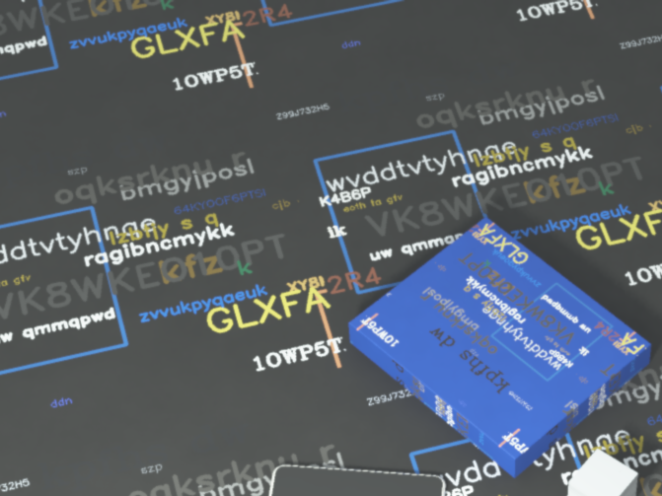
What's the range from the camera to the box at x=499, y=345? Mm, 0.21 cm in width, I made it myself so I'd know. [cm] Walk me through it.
0.21 cm can't be right, so I'll go by the picture.
True size ≈ 21.2 cm
Endpoints: (414, 272), (587, 415)
Size in the image = √((587 - 414)² + (415 - 272)²) = 224 px
Focal length ≈ 2260 px
Distance from the camera = focal length × true size / size in the image = 2260 × 21.2 / 224 = 213.9 cm
